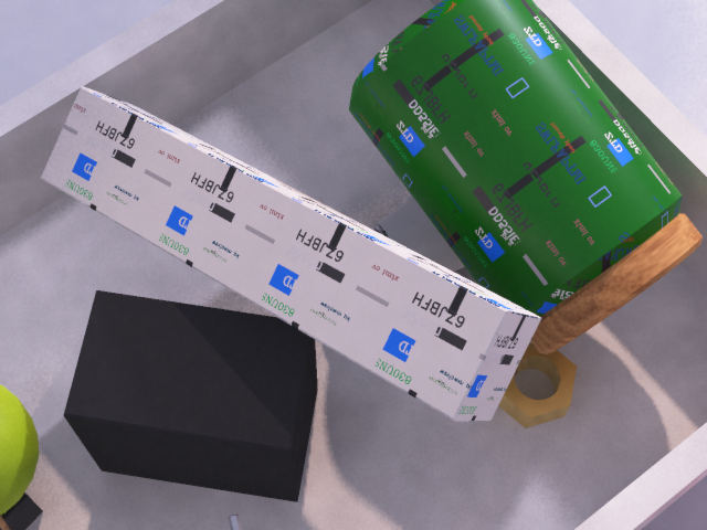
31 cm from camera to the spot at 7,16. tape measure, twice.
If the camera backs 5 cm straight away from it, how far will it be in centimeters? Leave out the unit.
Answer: 36
